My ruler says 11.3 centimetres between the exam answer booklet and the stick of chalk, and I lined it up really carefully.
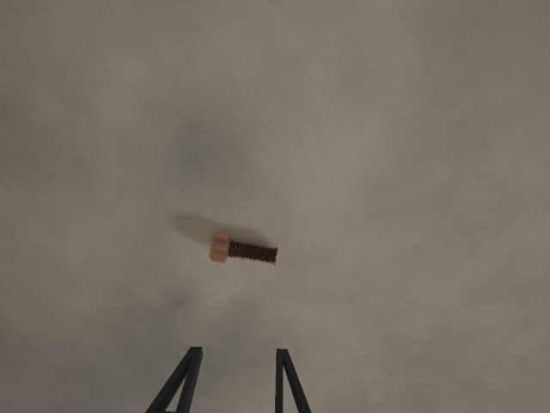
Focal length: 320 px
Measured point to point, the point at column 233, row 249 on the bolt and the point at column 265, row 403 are 13.9 centimetres apart.
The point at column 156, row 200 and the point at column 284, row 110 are 7.7 centimetres apart.
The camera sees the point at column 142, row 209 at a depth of 16 centimetres.
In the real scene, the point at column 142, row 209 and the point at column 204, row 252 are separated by 3.9 centimetres, point to point.
